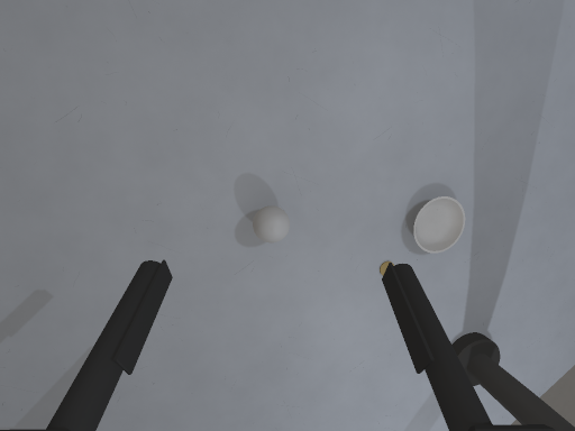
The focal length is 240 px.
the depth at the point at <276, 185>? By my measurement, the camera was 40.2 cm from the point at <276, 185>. Using the given value, 40.2 cm.
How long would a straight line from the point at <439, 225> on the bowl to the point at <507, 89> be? I get 27 cm.
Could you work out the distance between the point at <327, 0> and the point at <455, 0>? It comes to 21.6 cm.
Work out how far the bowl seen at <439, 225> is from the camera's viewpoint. Depth: 47 cm.
